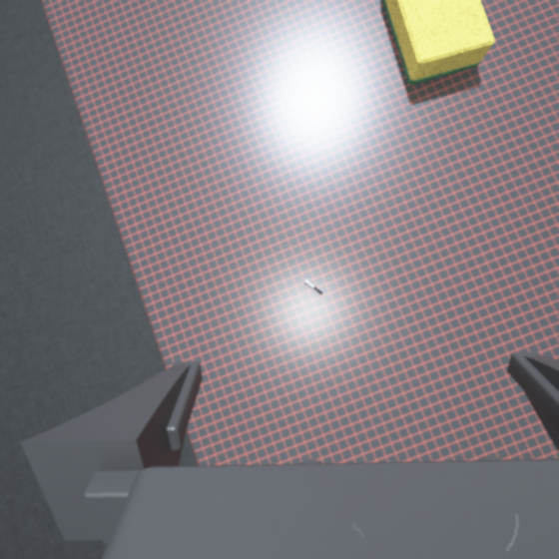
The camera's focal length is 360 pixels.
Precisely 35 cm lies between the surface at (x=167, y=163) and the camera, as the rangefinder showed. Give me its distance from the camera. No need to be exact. 35 cm
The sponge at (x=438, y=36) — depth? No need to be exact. 31 cm
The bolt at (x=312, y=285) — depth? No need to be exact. 32 cm
